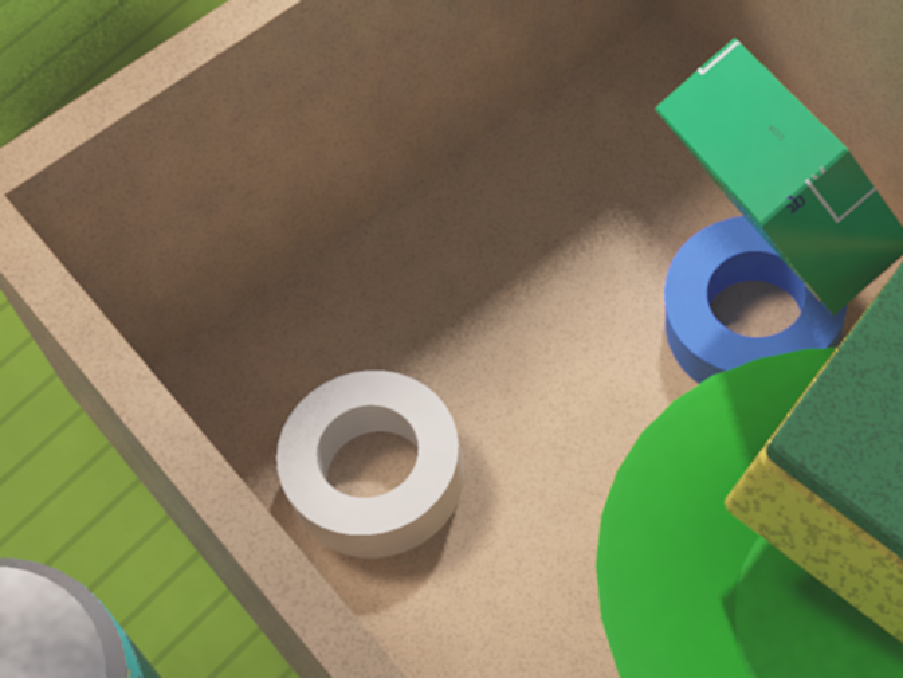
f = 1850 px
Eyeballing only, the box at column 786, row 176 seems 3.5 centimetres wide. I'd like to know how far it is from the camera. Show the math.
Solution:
Actual size ~ 3.2 cm
Edges: (743, 214), (832, 134)
Size in the image = sqrt((832 - 743)**2 + (214 - 134)**2) = 120 px
Distance from the camera = focal length * actual size / size in the image = 1850 * 3.2 / 120 = 49.3 cm
